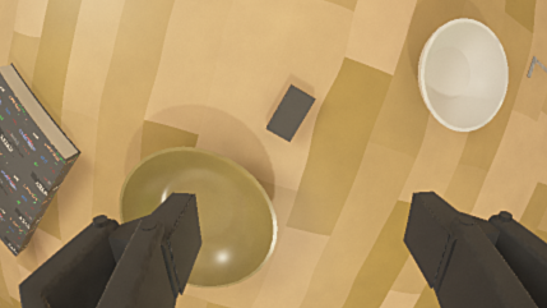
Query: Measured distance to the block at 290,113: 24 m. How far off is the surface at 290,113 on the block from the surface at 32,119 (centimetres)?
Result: 25.3 centimeters
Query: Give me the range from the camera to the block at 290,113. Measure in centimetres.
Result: About 24.5 centimeters, going by the photo. Is 24 m a typo?
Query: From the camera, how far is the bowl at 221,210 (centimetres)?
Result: 28.2 centimeters
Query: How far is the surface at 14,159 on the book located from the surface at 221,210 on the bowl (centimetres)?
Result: 24 centimeters
